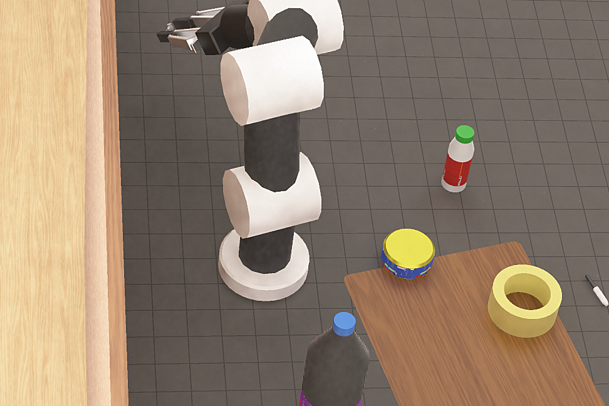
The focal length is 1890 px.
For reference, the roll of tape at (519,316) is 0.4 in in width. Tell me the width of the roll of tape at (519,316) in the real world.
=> About 0.4 feet, going by the photo. Is 0.4 in a typo?
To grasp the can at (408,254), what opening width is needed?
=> About 0.3 feet.
